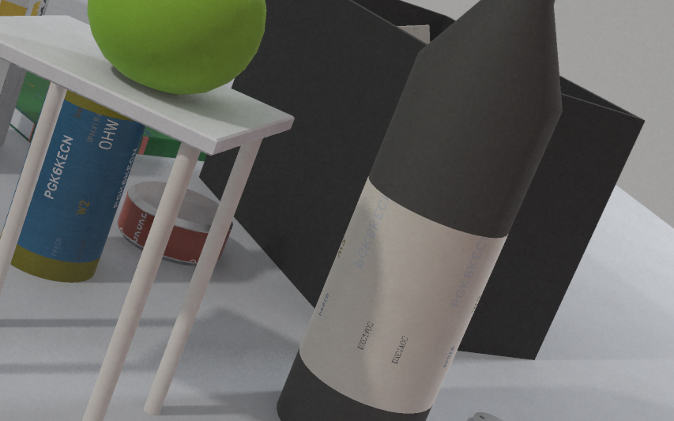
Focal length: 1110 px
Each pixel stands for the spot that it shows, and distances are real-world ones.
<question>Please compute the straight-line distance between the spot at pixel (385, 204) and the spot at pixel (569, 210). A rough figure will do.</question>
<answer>30 cm</answer>
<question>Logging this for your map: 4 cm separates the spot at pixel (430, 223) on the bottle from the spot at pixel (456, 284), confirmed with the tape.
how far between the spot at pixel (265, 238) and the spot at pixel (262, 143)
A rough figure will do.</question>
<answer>9 cm</answer>
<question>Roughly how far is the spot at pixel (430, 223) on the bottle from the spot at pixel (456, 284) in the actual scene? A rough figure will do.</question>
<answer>4 cm</answer>
